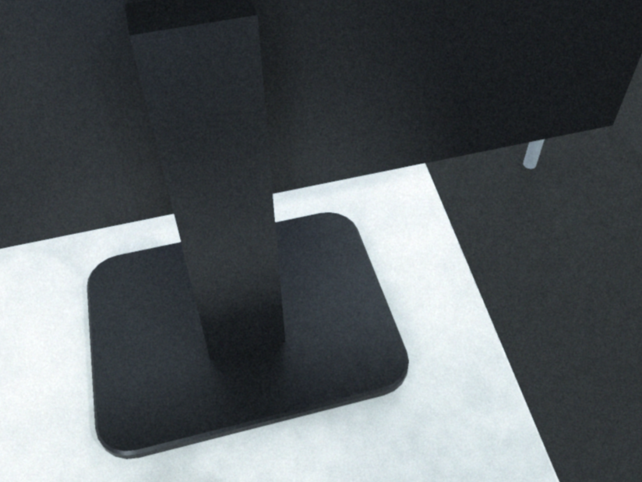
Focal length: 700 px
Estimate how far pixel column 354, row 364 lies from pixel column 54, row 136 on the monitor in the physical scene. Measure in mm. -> 256 mm
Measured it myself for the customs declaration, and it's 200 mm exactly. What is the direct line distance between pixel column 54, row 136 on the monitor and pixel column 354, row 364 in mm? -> 200 mm
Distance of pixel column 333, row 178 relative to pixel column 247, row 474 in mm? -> 155 mm
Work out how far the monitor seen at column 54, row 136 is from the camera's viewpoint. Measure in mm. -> 273 mm
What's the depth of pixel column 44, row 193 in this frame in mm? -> 294 mm
